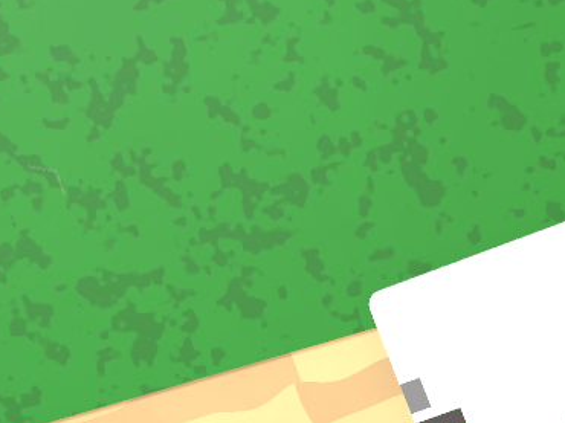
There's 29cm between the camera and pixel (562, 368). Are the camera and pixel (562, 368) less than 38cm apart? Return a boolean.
true
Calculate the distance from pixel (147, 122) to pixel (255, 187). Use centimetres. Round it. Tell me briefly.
Straight line: 3cm.
